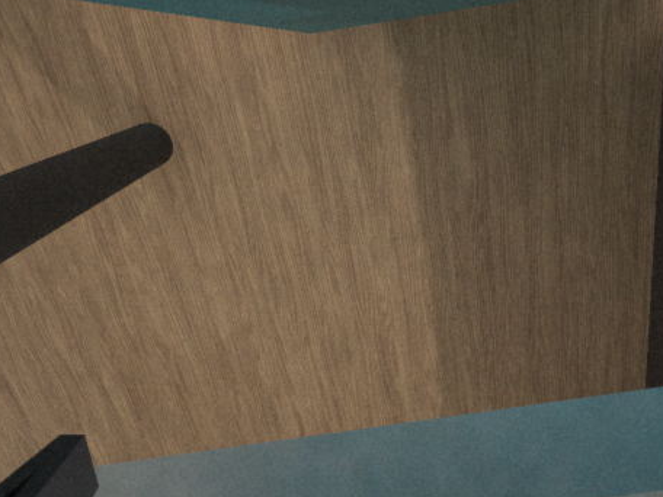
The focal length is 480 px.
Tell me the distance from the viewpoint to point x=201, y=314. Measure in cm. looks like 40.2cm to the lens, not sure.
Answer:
117.7
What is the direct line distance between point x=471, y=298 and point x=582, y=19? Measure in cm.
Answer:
63.4
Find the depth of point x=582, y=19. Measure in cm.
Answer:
85.8
